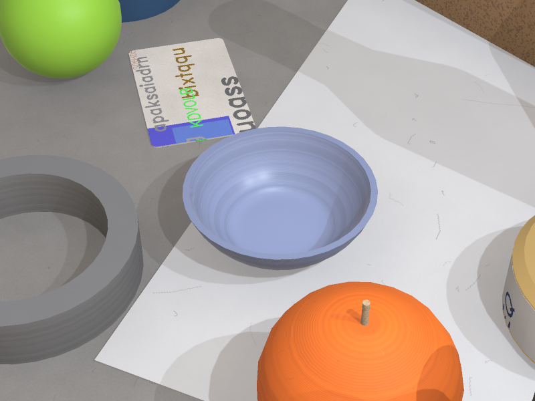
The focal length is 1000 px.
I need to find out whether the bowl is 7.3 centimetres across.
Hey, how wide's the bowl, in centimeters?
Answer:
8.4
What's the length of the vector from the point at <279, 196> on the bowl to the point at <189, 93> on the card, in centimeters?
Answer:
9.8
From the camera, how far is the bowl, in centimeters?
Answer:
46.7
